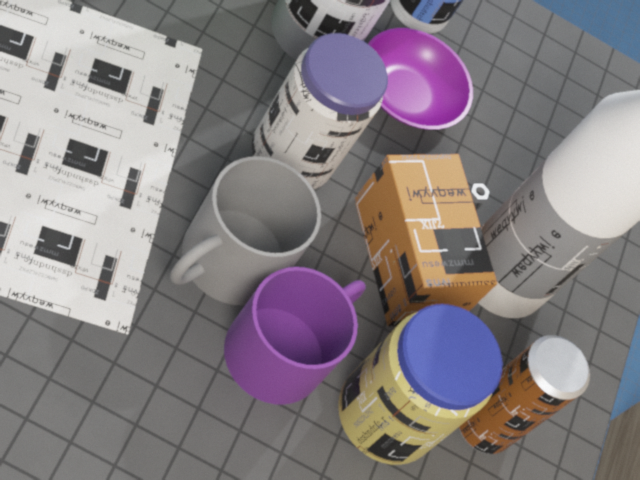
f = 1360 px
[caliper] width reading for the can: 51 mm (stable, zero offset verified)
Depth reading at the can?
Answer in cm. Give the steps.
Actual span = 5.1 cm (given)
Endpoints: (503, 369), (542, 421)
Span in the image = √((542 − 503)² + (421 − 369)²) = 65 px
Depth = focal length × actual span ÷ span in the image = 1360 × 5.1 ÷ 65 = 106.7 cm
